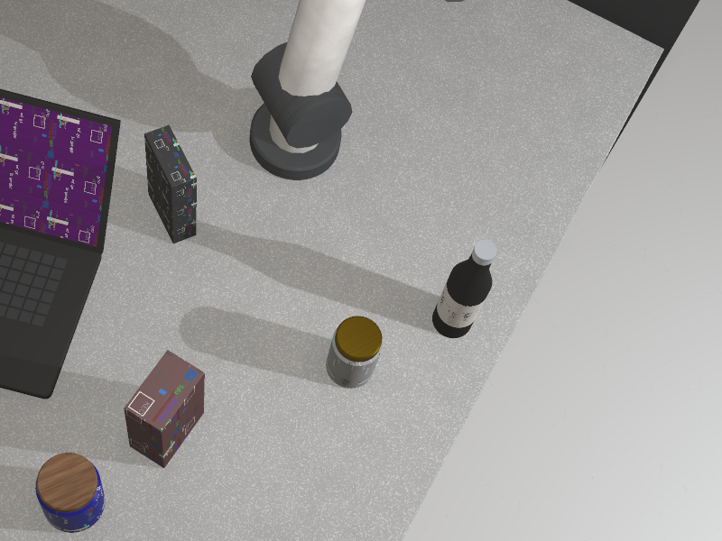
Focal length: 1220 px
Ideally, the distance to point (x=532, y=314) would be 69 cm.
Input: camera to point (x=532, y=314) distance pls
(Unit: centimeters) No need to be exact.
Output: 266 cm
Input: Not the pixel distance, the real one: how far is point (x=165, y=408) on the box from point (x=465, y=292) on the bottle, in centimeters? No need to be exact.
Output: 44 cm
